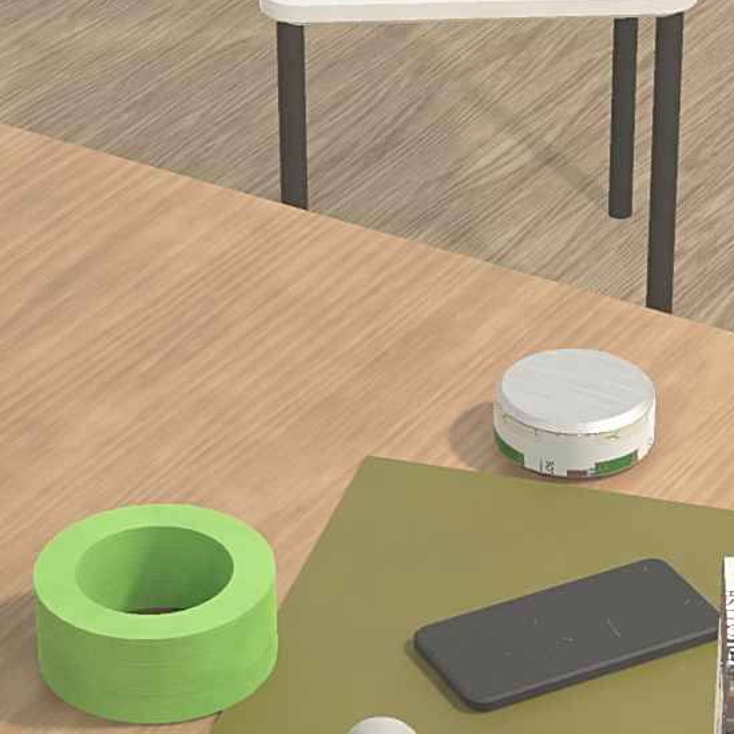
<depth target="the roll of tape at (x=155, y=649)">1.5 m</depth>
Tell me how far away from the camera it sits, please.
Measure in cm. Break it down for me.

Distance from the camera ≈ 150.0 cm, as given
So the depth is 150.0 cm.
